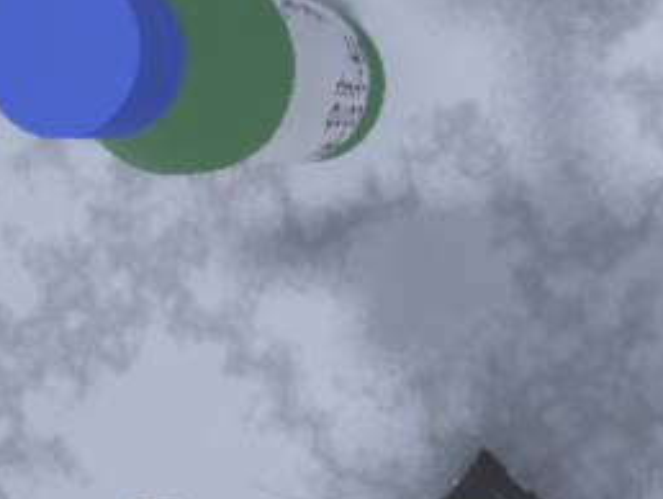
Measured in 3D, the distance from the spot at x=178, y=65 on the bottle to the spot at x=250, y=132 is 2.4 cm.
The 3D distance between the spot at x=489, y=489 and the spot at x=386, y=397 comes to 4.2 cm.
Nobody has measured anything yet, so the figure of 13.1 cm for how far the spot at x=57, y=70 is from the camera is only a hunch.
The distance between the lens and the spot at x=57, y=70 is 13.8 cm.
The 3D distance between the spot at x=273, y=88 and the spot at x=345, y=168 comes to 7.6 cm.
